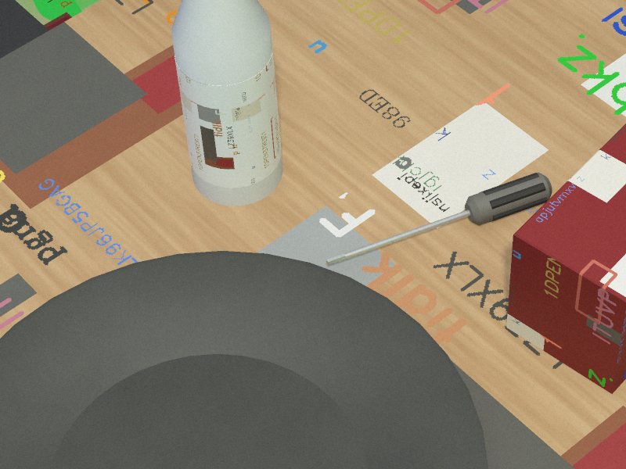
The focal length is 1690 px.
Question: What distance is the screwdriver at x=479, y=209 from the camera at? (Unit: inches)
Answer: 35 inches

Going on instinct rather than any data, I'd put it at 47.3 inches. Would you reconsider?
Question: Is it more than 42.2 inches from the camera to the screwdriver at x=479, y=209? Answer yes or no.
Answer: no

